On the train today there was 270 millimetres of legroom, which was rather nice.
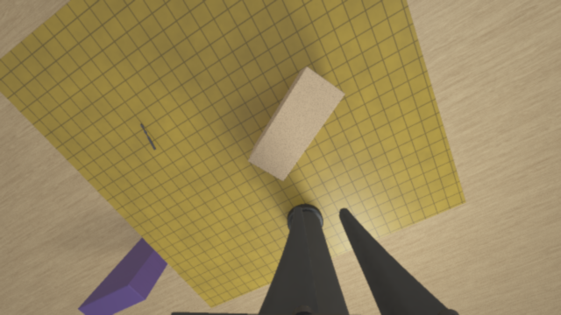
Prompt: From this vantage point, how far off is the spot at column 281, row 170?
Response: The distance between the lens and the spot at column 281, row 170 is 370 millimetres.

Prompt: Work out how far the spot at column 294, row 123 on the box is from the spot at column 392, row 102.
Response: From the spot at column 294, row 123 on the box to the spot at column 392, row 102 it is 232 millimetres.

